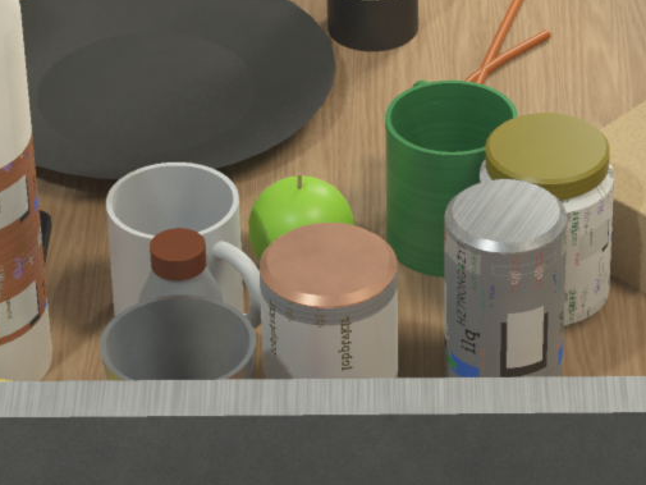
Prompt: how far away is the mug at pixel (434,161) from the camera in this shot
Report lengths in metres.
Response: 1.81 metres

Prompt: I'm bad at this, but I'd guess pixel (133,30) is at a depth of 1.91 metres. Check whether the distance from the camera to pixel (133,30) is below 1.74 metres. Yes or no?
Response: no

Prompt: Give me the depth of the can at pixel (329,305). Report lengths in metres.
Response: 1.66 metres

